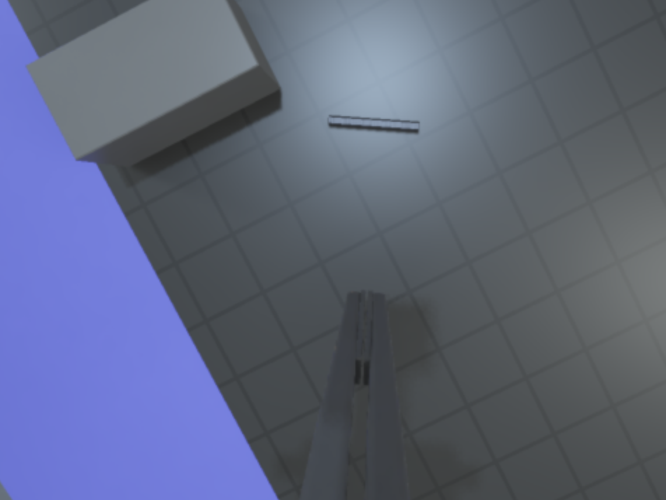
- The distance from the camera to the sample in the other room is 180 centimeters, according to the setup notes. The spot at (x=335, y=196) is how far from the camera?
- 24.9 centimeters
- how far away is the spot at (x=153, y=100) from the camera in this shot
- 20.8 centimeters
